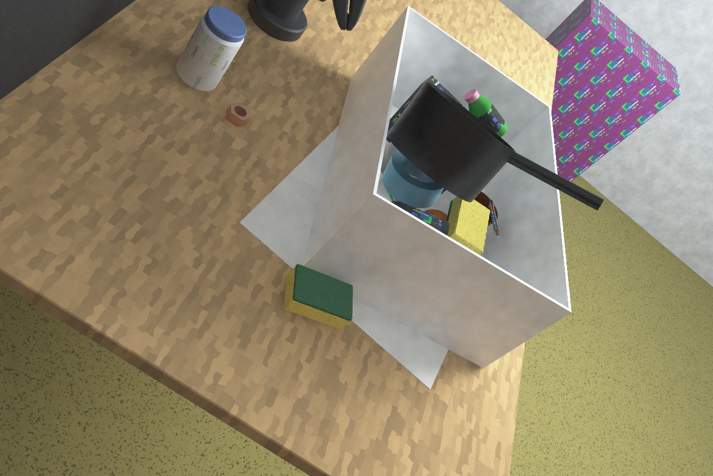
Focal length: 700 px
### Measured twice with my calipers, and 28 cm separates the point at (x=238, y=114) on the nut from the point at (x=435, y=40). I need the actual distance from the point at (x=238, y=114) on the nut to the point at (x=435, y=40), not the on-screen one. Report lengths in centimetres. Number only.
28

